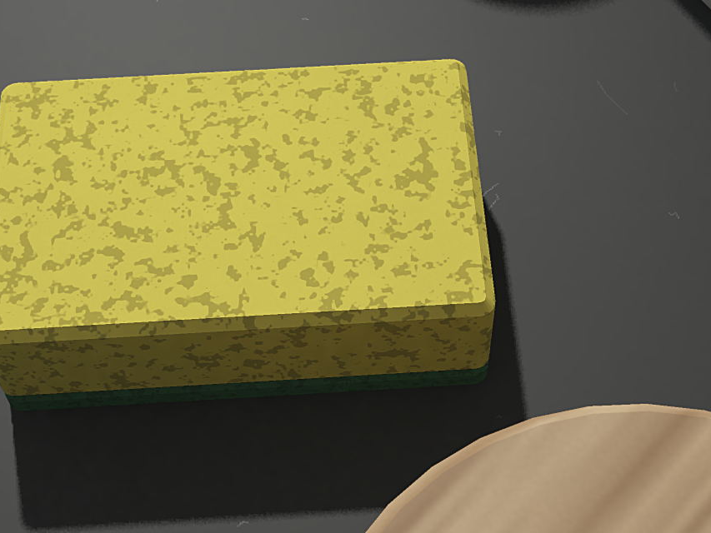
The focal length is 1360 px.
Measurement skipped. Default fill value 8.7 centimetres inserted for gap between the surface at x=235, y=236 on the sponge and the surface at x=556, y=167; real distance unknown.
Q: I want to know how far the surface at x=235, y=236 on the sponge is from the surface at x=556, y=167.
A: 8.8 centimetres
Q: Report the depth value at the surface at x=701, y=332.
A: 29.9 centimetres
